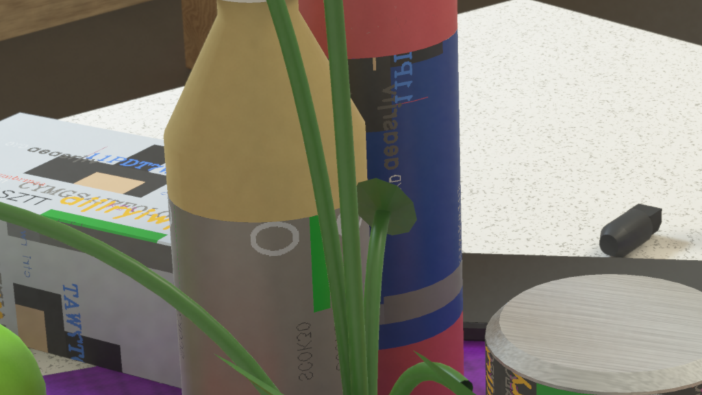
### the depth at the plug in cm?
Roughly 86.7 centimeters from the viewpoint.

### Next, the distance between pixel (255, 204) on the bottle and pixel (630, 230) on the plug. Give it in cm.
~30.2 centimeters

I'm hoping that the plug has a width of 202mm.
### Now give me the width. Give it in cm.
I'd put it at 1.6 centimeters.

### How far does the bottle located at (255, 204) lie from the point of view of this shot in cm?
It's about 60.7 centimeters away.

